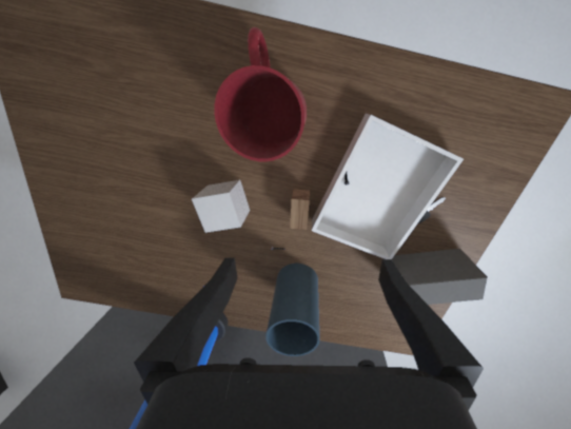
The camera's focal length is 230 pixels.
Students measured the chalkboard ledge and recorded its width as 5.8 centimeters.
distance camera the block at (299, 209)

32.6 centimeters

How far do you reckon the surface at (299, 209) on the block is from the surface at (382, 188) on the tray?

12.8 centimeters

